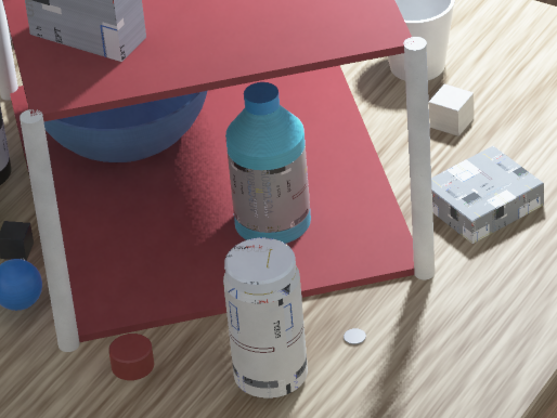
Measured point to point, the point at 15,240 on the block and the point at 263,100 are 0.26 m apart.
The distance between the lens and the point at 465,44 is 2.4 m.
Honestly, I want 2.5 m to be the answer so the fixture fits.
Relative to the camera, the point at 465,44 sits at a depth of 2.4 m.
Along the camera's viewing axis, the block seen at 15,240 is 2.18 m out.
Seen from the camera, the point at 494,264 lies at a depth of 2.15 m.
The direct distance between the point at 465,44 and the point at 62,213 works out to 0.44 m.
